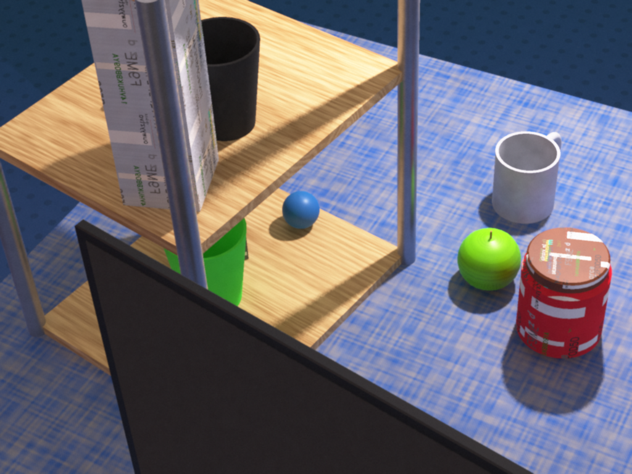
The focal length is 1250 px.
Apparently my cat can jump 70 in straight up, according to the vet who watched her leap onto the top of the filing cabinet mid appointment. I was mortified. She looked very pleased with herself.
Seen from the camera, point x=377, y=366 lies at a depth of 50.8 in.
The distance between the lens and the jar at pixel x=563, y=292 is 47.9 in.
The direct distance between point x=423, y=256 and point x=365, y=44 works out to 16.4 in.
